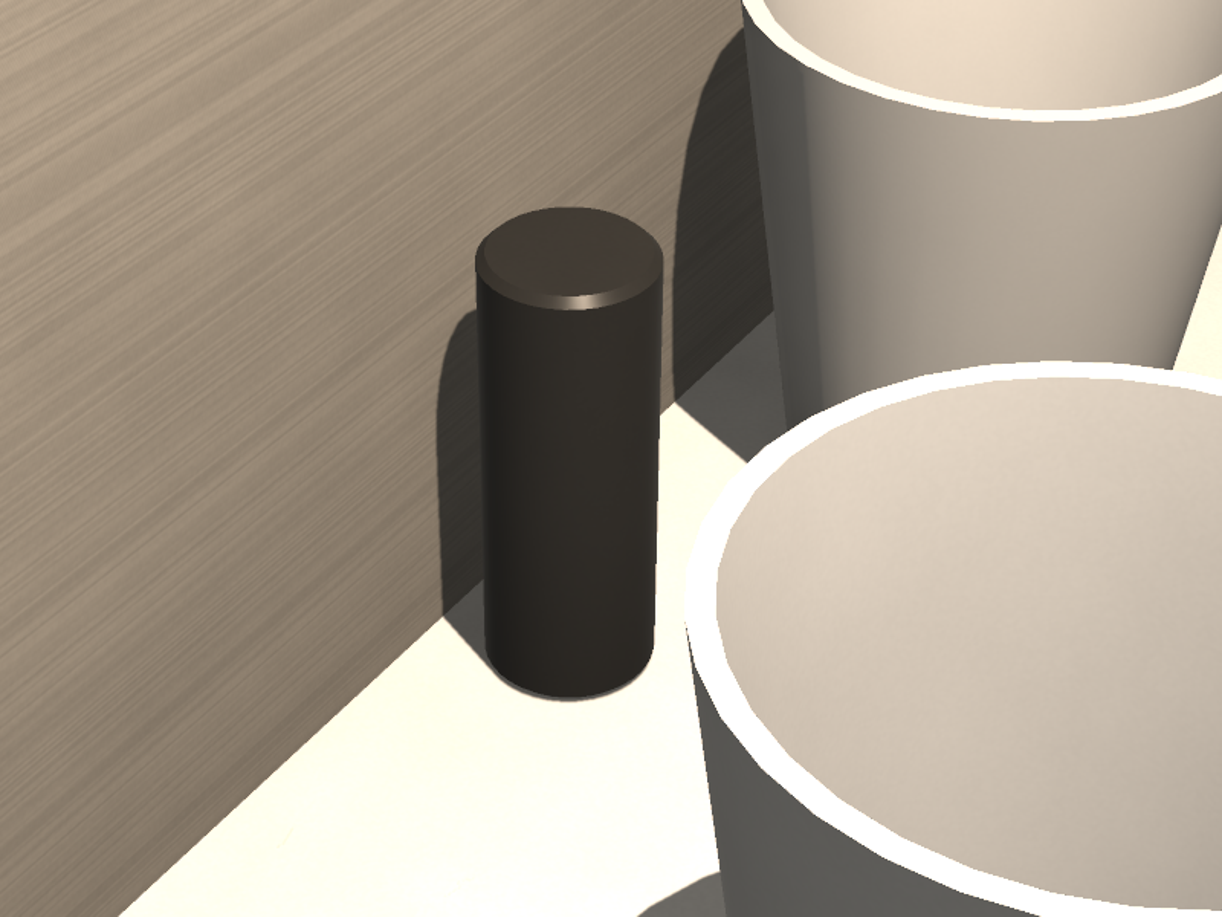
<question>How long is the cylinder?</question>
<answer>It comes to about 73 mm.</answer>
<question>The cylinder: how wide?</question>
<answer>25 mm wide.</answer>
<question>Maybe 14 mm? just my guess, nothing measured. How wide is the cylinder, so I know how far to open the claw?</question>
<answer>I'd estimate 25 mm.</answer>
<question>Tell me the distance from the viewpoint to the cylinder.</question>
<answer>Looks like 357 mm.</answer>
